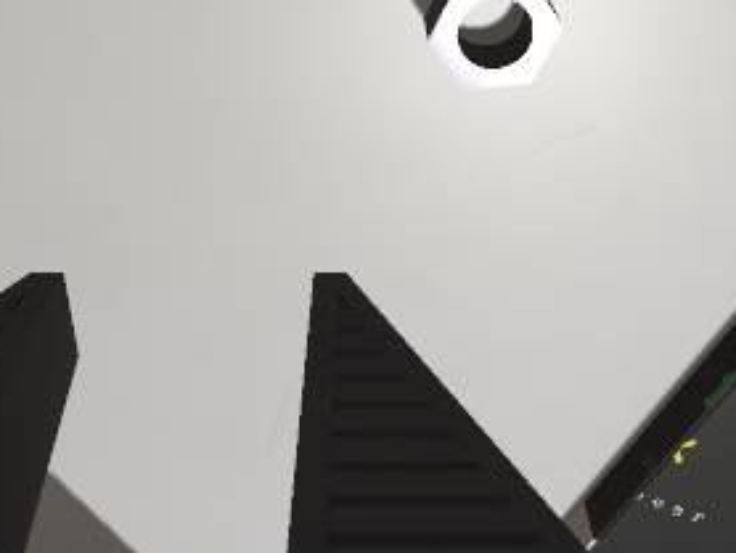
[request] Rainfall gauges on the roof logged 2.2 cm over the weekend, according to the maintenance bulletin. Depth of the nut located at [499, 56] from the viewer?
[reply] Relative to the camera, the nut located at [499, 56] sits at a depth of 24 cm.
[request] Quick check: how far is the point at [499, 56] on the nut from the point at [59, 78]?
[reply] The distance from the point at [499, 56] on the nut to the point at [59, 78] is 10.2 cm.
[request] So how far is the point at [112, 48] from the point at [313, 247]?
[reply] The distance from the point at [112, 48] to the point at [313, 247] is 7.2 cm.
